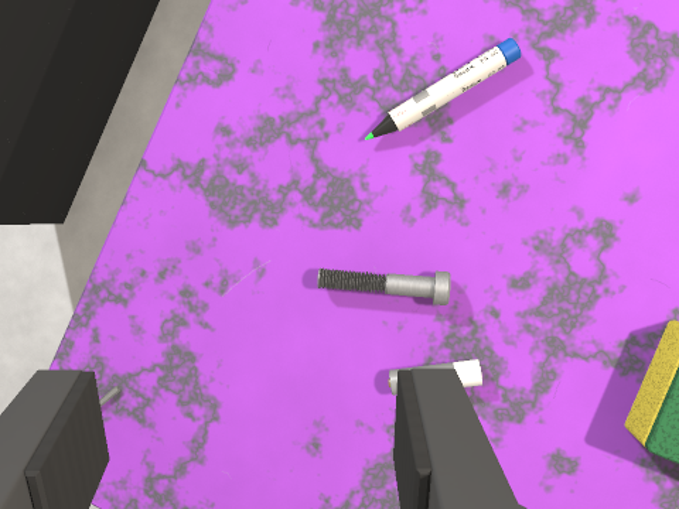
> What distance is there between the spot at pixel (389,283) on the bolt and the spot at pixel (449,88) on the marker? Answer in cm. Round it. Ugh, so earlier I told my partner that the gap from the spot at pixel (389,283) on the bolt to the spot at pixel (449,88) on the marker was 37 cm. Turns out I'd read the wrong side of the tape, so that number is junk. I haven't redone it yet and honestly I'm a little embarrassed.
11 cm
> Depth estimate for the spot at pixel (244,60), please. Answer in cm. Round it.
38 cm
